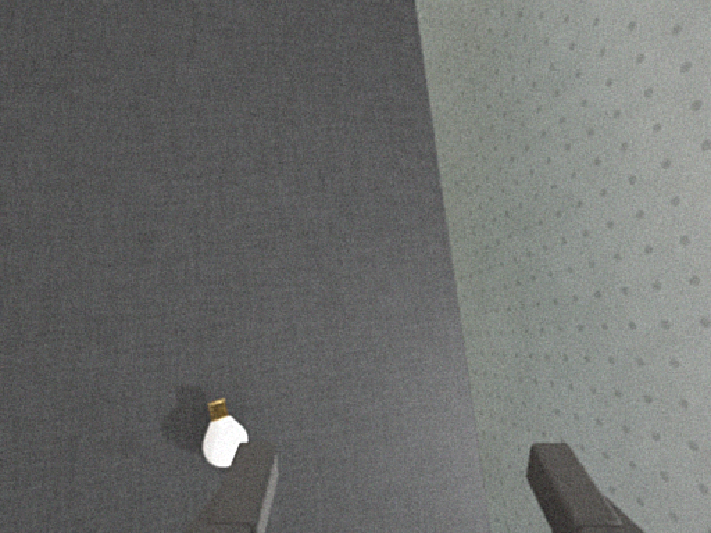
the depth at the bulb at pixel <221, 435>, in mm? The depth is 253 mm.
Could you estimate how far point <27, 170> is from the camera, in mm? About 284 mm.
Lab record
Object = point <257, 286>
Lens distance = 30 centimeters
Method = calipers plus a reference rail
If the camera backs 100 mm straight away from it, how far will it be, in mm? It works out to 400 mm.
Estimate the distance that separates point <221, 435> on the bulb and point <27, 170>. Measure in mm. I get 234 mm.
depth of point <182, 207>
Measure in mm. The camera is 301 mm from point <182, 207>.
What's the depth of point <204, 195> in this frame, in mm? 305 mm from the camera.
